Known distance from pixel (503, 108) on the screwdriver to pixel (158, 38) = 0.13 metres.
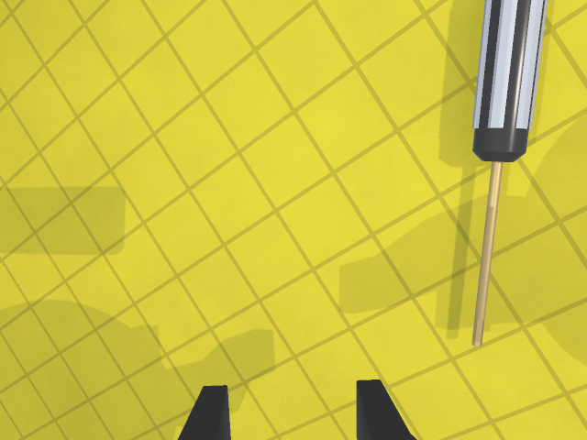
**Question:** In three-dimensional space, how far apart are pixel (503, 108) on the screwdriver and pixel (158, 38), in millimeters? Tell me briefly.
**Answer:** Straight line: 130 mm.

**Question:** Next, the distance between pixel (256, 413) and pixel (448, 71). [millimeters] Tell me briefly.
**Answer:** It comes to 156 mm.

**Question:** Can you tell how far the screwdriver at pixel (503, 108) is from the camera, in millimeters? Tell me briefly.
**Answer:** The depth is 124 mm.

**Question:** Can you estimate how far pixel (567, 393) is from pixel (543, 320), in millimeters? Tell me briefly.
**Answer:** 28 mm

